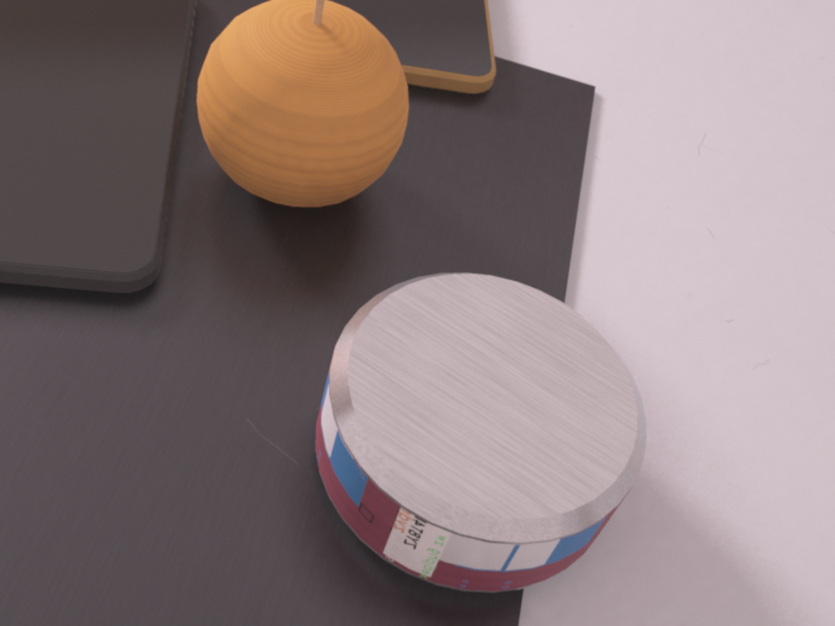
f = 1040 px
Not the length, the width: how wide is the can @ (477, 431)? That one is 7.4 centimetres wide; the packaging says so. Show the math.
Real size ~ 7.4 cm (from the question)
No estimate is needed, so the answer is 7.4 cm.
